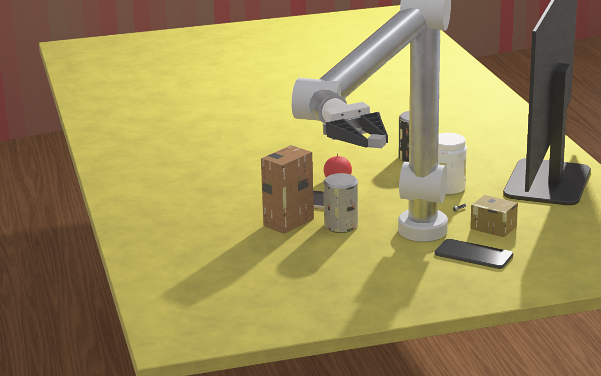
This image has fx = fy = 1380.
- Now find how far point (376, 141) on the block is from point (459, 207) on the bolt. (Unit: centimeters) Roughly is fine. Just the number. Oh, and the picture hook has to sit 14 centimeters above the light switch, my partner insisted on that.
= 66
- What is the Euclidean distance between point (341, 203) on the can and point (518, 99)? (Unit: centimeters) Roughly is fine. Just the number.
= 92
